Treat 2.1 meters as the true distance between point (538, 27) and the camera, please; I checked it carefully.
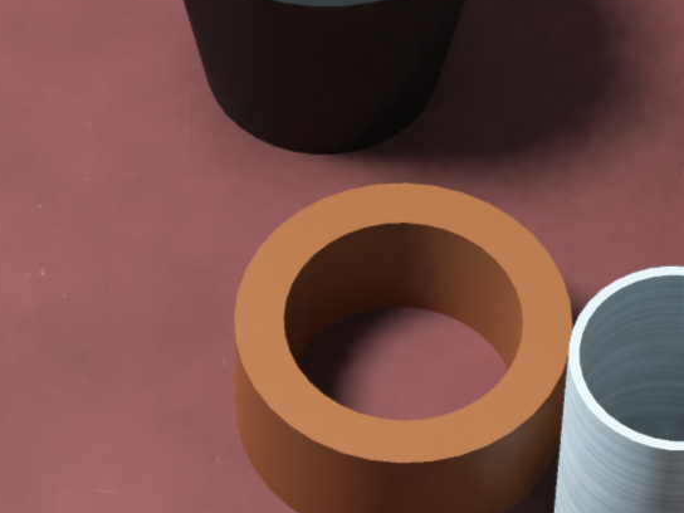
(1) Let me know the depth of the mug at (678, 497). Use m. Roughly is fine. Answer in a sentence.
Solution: The camera is 1.8 meters from the mug at (678, 497).
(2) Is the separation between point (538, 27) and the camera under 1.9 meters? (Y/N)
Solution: N
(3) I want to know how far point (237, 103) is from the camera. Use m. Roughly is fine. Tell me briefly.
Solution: Depth: 2 meters.
